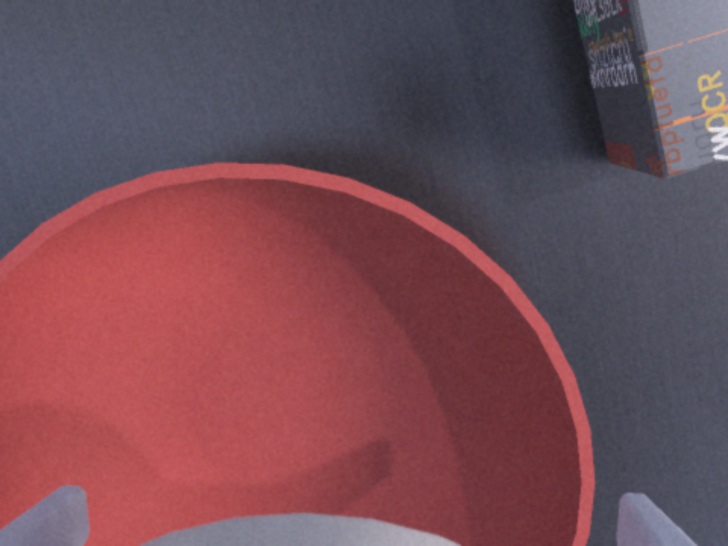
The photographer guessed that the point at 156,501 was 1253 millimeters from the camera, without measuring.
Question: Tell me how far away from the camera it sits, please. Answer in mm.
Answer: Approximately 200 millimeters.

